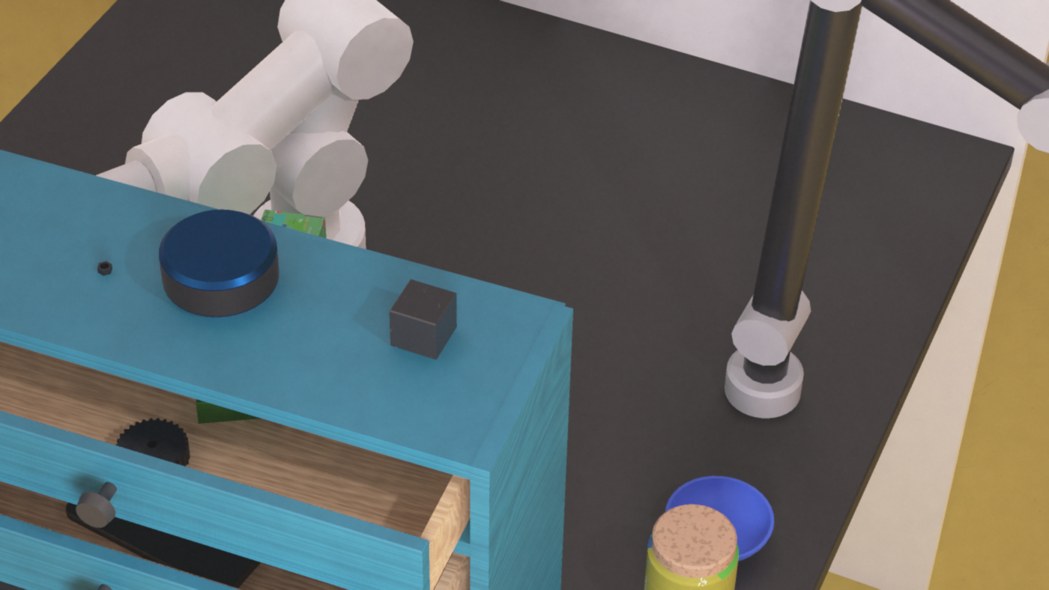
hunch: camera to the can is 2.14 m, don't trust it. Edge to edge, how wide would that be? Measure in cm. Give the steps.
Depth ≈ 163.9 cm
Endpoints: (160, 268), (277, 258)
Size in pixels = √((277 − 160)² + (268 − 258)²) = 117 px
Focal length ≈ 2290 px
True size = depth × size in pixels / focal length = 163.9 × 117 / 2290 = 8.4 cm
